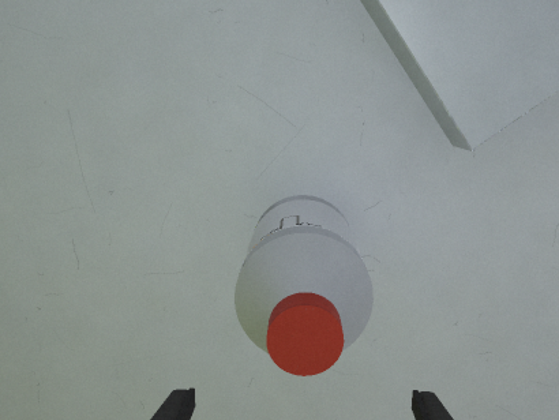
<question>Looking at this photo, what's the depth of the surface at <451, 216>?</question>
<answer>About 12.1 inches.</answer>
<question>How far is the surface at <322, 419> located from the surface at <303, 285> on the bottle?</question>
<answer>Looks like 7.4 inches.</answer>
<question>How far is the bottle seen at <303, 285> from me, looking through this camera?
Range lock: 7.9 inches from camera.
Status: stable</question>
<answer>The depth is 7.9 inches.</answer>
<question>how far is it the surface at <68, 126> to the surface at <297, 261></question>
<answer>7.2 inches</answer>
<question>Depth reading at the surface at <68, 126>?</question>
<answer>Depth: 12.1 inches.</answer>
